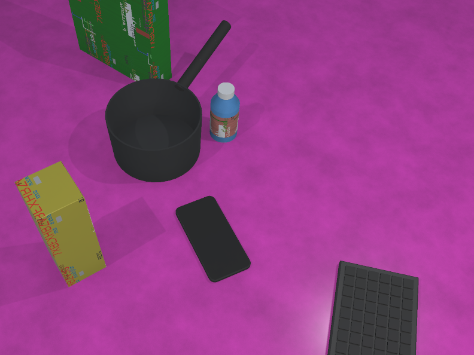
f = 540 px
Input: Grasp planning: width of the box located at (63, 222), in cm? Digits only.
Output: 6.9
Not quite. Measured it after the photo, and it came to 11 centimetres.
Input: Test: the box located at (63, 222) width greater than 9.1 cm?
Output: Yes
